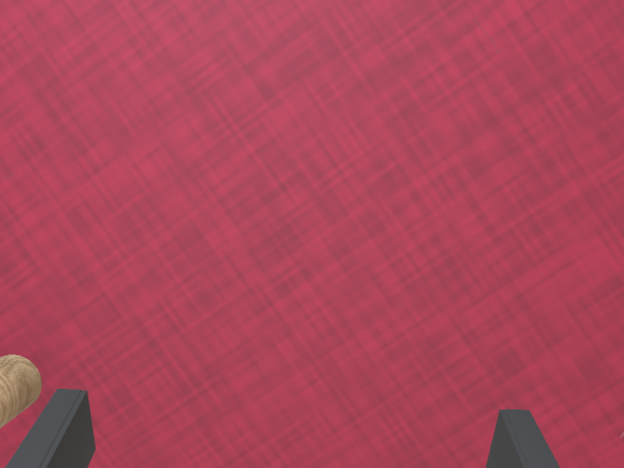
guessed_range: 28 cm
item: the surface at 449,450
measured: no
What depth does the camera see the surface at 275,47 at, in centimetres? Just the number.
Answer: 21.3
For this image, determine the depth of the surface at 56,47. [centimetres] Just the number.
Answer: 21.6
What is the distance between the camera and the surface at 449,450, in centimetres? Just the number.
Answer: 22.5
